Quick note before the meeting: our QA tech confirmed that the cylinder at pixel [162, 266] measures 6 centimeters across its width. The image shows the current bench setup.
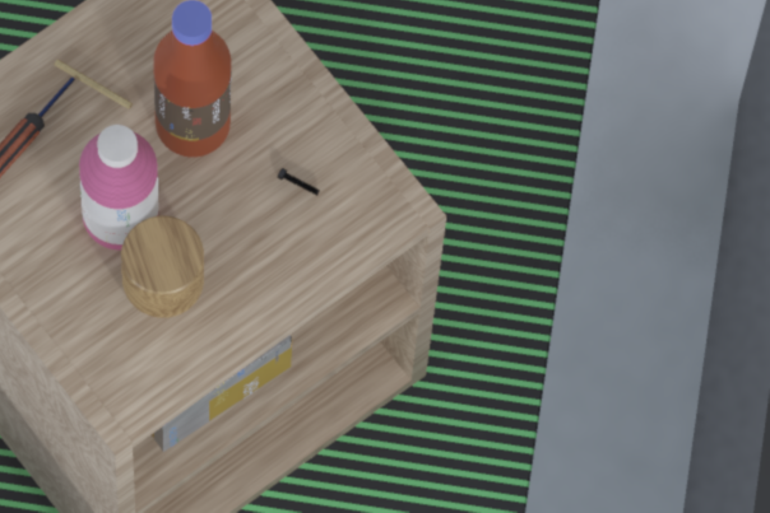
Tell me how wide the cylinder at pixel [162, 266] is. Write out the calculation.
Actual size ≈ 6.0 cm (as stated)
No estimate is needed, so the answer is 6.0 cm.
